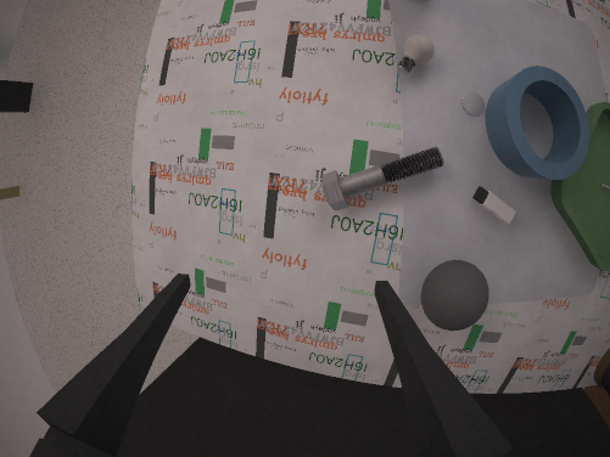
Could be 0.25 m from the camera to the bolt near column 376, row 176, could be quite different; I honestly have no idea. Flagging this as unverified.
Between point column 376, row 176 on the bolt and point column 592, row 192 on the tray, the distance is 0.271 m.
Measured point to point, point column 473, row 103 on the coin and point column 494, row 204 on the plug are 0.1 m apart.
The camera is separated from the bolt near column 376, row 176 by 0.226 m.
